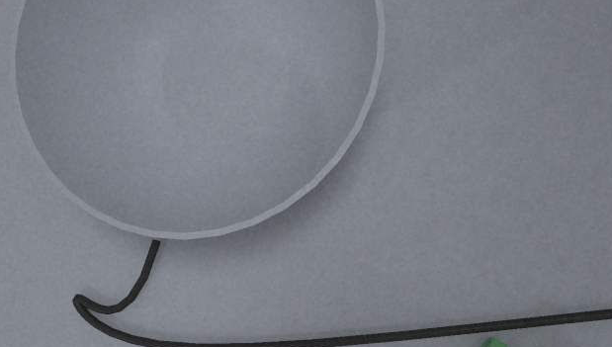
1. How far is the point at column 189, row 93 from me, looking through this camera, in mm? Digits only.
308
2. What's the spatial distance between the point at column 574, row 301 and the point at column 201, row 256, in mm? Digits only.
193
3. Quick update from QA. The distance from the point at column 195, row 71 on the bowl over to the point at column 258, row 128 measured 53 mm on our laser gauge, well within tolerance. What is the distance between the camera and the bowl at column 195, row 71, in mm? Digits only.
324
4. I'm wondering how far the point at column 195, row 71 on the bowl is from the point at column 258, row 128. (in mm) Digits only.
53
